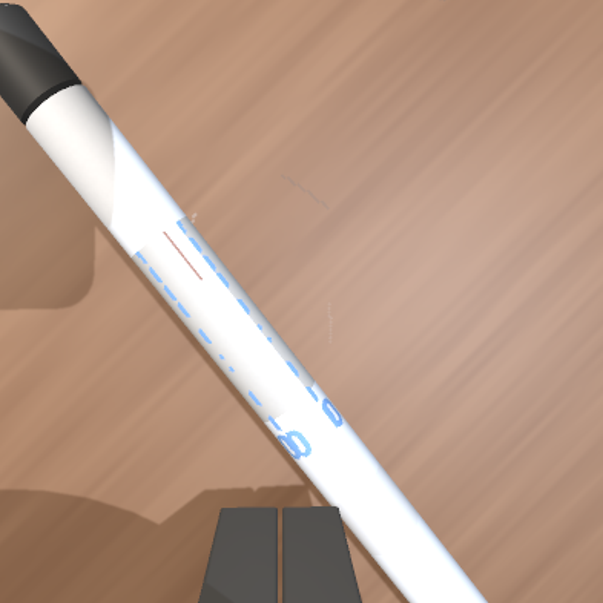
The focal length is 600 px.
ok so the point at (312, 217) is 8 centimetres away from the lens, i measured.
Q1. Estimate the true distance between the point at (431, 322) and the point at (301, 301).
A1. Straight line: 2 centimetres.

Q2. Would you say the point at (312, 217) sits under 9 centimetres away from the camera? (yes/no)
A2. Yes.

